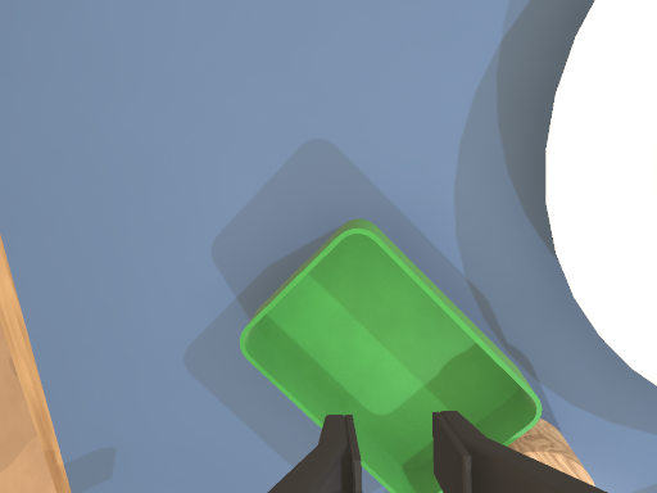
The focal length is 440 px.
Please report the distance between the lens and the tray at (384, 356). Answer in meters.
0.235 metres
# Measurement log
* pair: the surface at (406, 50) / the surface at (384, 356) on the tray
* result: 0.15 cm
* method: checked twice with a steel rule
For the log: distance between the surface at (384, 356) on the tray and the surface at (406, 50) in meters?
Roughly 0.154 metres. The 0.15 cm figure must have the wrong number or unit.
